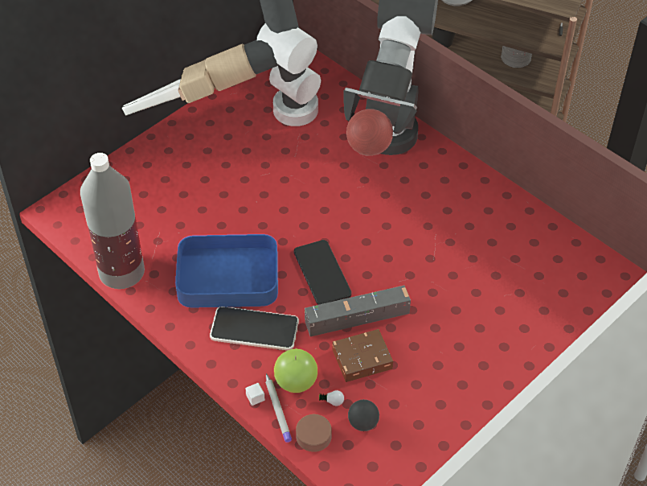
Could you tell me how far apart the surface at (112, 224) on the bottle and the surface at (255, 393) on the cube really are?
The 3D distance between the surface at (112, 224) on the bottle and the surface at (255, 393) on the cube comes to 39 centimeters.

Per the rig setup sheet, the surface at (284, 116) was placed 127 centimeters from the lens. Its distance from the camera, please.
The surface at (284, 116) sits 127 centimeters from the camera.

